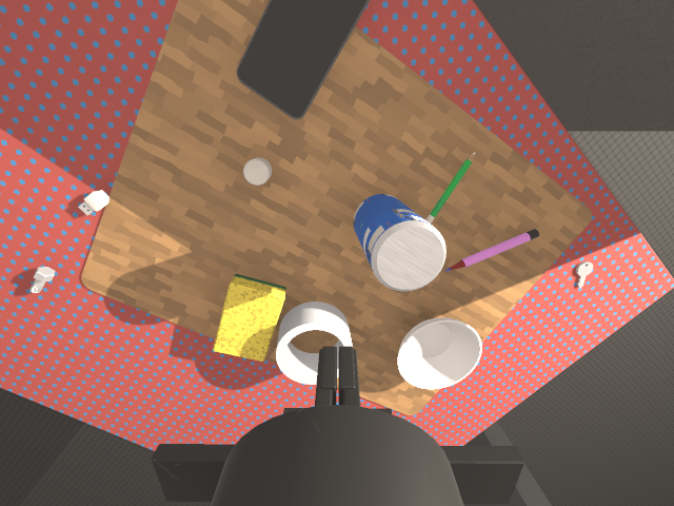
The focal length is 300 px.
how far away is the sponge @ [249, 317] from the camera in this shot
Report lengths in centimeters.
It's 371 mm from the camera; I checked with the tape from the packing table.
37.1
